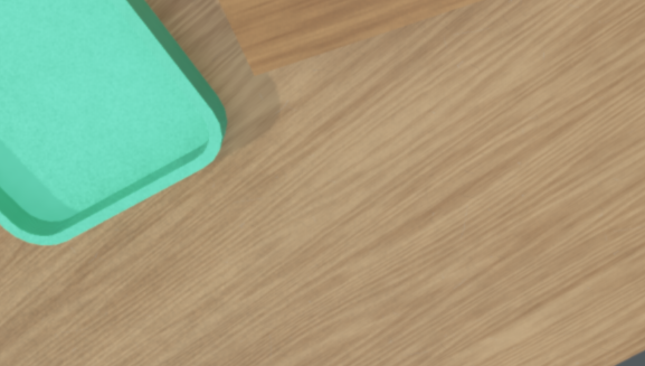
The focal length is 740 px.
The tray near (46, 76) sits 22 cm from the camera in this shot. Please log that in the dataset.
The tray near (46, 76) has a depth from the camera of 22 cm.
